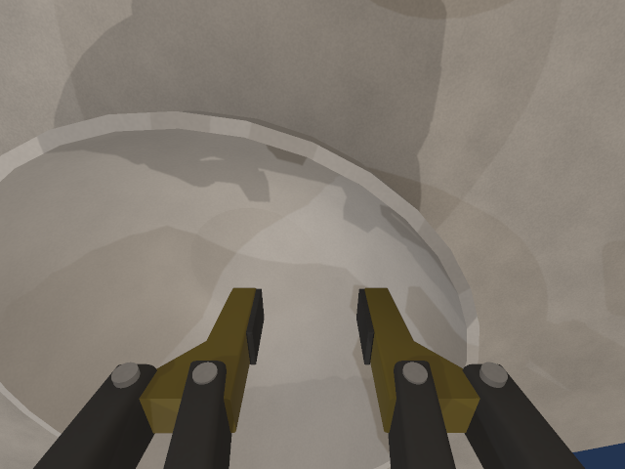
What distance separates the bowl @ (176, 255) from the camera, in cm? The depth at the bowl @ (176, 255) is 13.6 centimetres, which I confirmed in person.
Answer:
13.6 centimetres.
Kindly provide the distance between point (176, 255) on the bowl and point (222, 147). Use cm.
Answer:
I get 6.3 centimetres.
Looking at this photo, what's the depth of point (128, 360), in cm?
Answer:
That's 13.3 centimetres.
